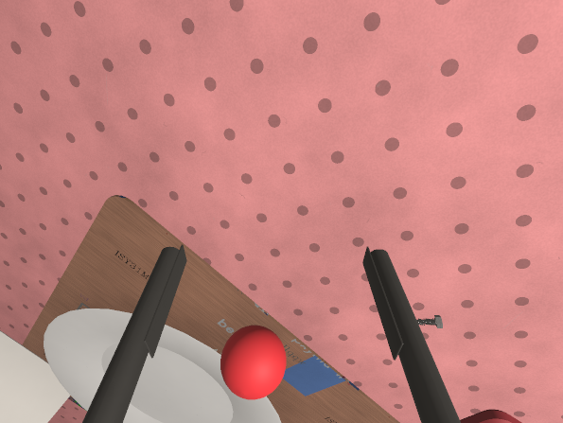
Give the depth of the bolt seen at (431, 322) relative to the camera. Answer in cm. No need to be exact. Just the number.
17
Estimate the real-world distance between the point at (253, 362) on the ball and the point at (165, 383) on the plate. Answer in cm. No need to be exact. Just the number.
15
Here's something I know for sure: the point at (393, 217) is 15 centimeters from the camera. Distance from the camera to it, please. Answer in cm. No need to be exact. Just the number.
15
